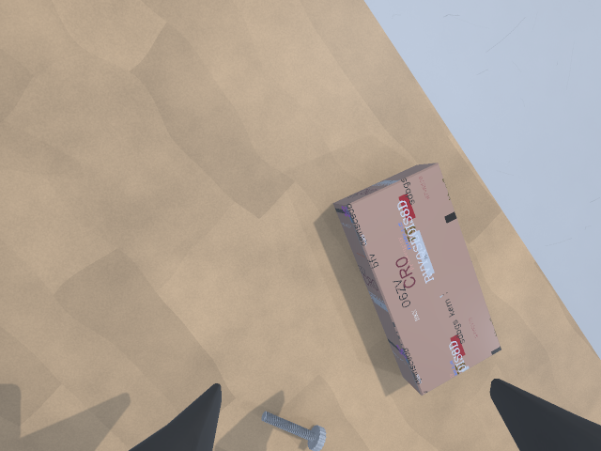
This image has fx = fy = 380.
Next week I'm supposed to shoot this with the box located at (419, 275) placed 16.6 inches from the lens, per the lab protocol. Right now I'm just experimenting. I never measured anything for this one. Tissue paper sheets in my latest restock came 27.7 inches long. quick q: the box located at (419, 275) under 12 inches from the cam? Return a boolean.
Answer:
True
